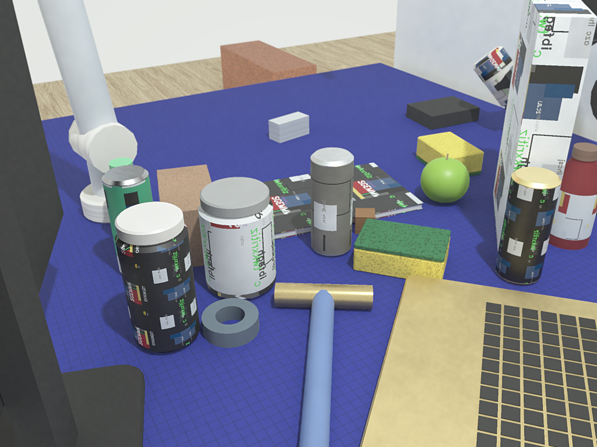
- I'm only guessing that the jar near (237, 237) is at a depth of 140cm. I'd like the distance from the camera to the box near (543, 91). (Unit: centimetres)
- About 65.3cm
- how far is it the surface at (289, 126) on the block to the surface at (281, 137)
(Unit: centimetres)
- About 2.5cm
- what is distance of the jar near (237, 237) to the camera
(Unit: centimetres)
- About 64.9cm
